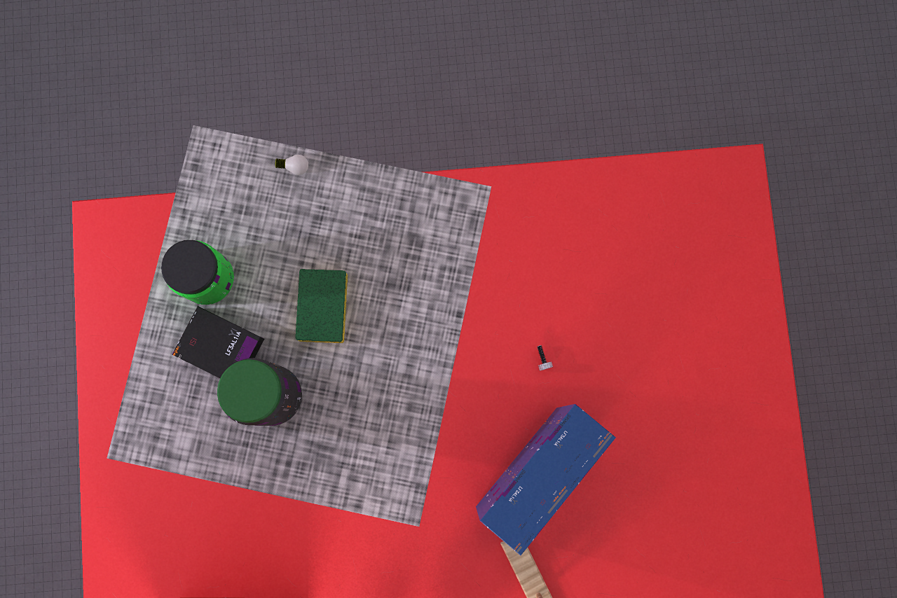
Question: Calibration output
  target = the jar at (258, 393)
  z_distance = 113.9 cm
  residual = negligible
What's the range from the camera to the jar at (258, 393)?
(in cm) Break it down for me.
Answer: Depth ≈ 113.9 cm (given)
There's nothing to calculate: the depth is 113.9 cm.
